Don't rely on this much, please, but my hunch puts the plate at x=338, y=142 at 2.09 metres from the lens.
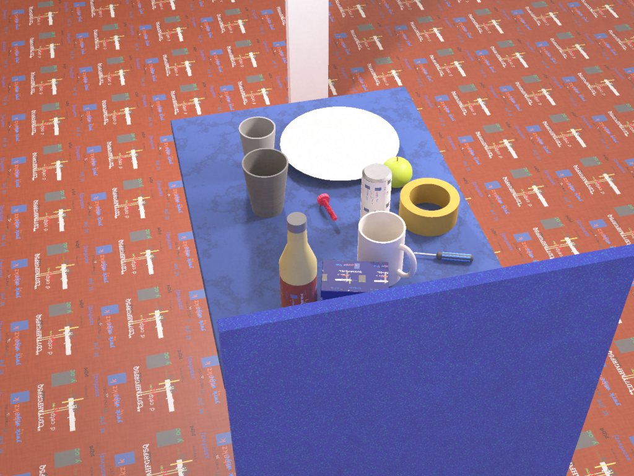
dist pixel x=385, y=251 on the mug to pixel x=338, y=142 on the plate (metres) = 0.42
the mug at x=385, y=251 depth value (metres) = 1.53
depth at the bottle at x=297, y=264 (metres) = 1.41
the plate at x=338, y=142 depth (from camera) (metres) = 1.88
